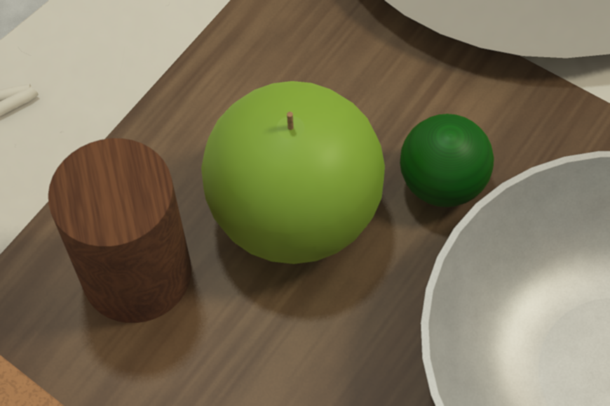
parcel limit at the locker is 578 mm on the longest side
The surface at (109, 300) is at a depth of 536 mm.
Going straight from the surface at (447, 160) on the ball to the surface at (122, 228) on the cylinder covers 148 mm.
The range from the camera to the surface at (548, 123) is 602 mm.
